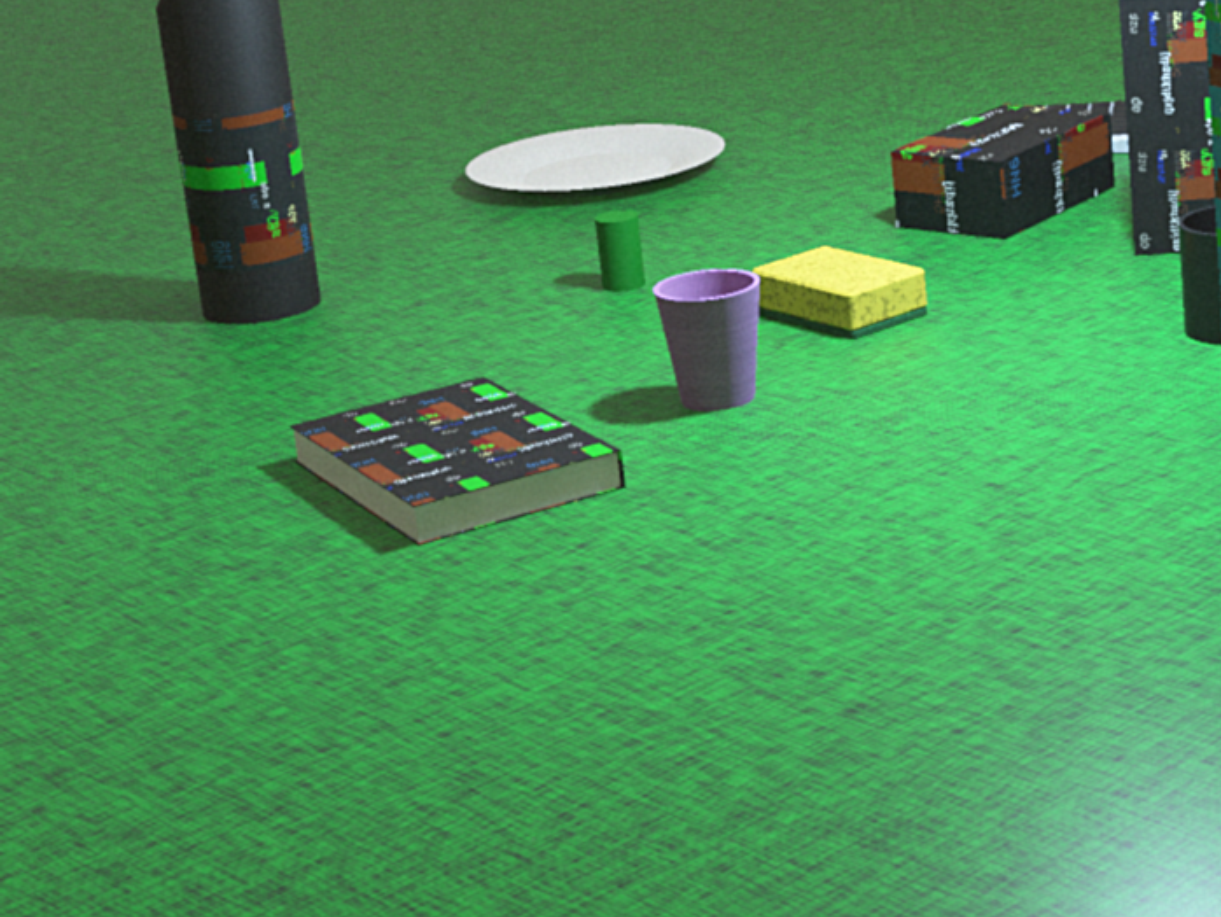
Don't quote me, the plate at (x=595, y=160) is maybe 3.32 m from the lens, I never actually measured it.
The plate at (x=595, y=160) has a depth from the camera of 2.61 m.
